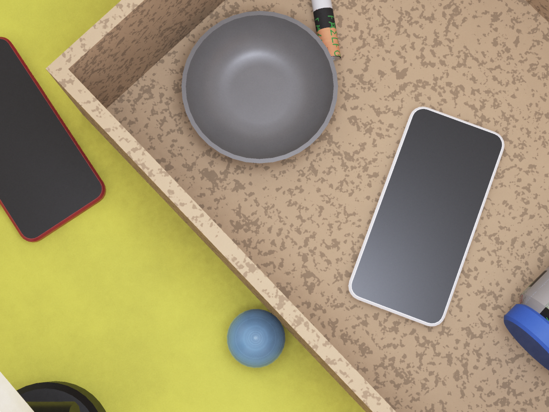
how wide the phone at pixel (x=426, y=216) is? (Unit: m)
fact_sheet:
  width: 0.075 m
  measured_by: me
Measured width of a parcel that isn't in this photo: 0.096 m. 0.075 m.
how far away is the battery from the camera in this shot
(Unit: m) Approx. 0.784 m.
